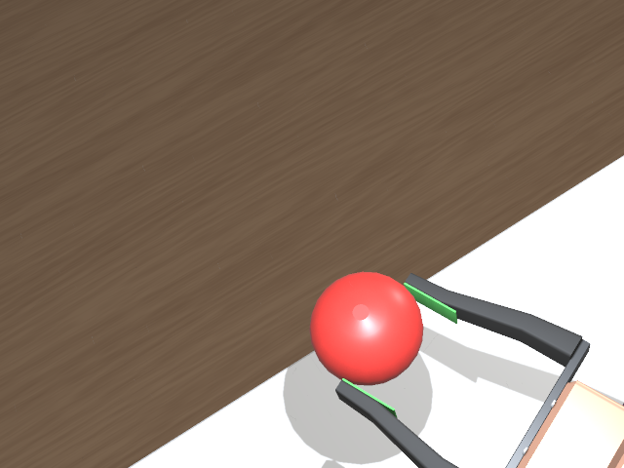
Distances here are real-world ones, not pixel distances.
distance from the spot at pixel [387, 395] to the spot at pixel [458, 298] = 291 mm
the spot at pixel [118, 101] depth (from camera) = 2233 mm
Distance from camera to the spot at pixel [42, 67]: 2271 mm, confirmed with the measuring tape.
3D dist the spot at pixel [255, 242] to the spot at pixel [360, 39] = 464 mm
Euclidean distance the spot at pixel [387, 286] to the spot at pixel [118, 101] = 1506 mm
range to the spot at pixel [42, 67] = 2271 mm
